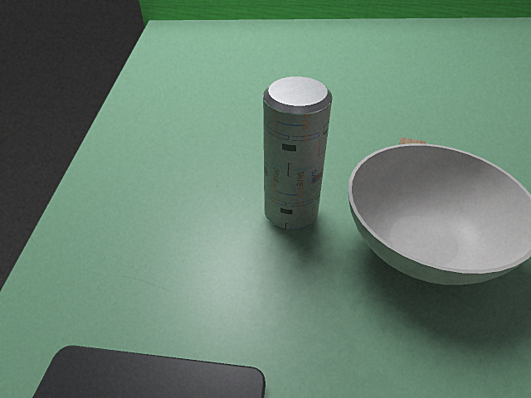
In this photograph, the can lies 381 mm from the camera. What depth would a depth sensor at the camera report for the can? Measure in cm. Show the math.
Distance ≈ 38.1 cm (given)
So the depth is 38.1 cm.
